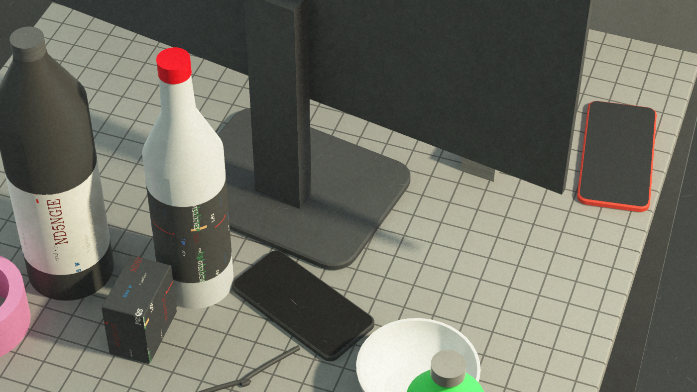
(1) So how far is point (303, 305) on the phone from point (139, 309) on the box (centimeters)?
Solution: ~18 cm
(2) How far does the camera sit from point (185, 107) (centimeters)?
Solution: ~141 cm
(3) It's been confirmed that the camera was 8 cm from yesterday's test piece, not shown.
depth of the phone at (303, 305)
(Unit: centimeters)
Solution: ~157 cm
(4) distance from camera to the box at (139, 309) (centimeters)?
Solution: ~148 cm
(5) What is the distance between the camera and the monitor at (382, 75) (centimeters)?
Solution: ~150 cm
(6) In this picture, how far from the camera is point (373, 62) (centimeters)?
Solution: ~149 cm
